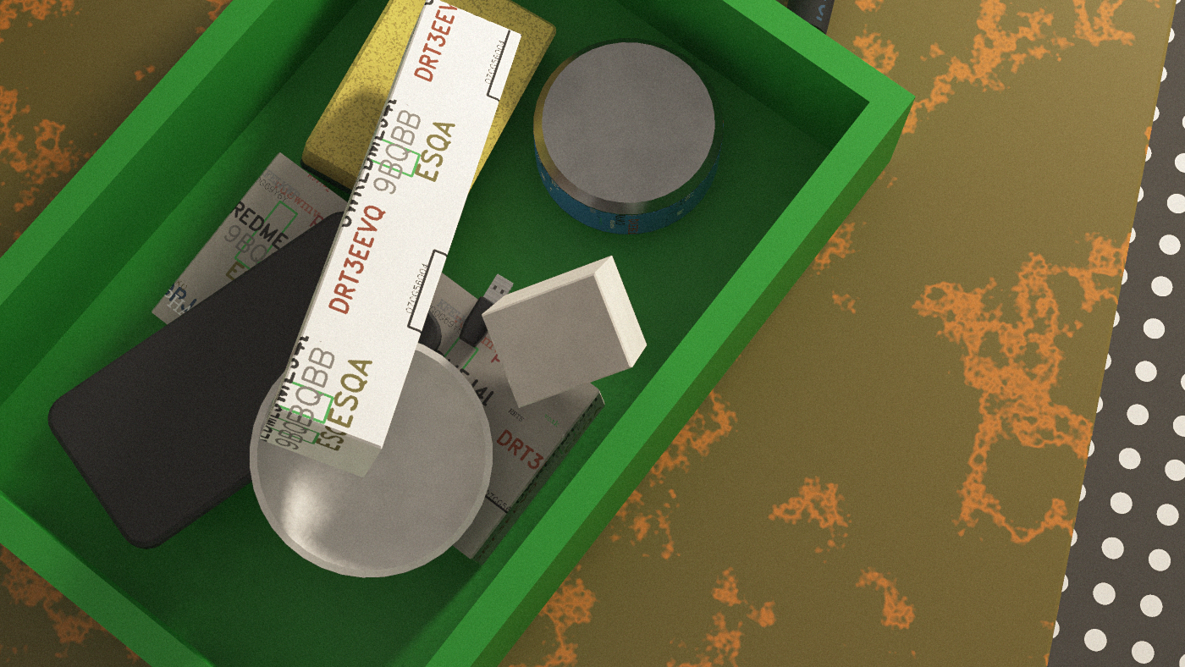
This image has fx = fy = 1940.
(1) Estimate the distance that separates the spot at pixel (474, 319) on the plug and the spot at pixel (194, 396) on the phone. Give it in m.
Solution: 0.121 metres
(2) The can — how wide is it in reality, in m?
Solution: 0.084 metres
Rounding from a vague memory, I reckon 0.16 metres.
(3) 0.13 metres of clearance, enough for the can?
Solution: yes
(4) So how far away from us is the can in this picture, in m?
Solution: 0.86 metres
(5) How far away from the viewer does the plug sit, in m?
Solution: 0.811 metres
